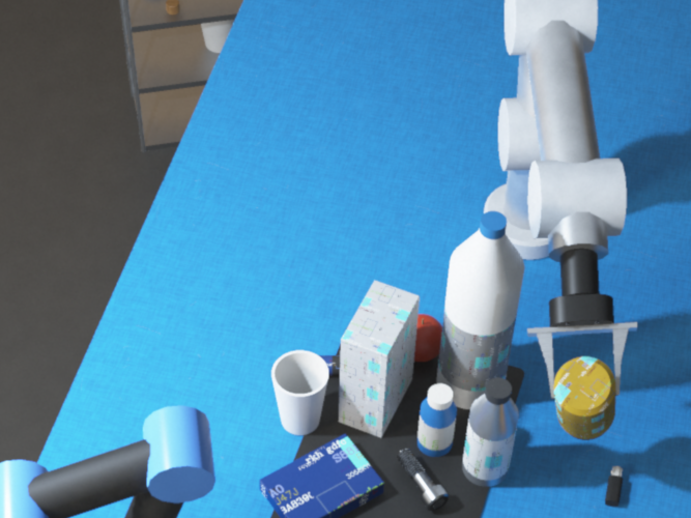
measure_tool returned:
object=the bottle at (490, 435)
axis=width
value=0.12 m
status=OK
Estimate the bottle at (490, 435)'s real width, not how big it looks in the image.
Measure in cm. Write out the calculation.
True size = 12.0 cm (given)
No estimate is needed, so the answer is 12.0 cm.
